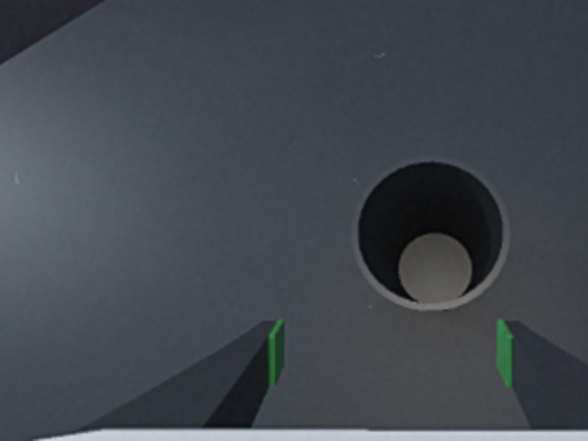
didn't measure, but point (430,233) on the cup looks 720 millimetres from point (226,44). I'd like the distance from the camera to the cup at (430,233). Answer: 344 millimetres
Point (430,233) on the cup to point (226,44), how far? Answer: 206 millimetres
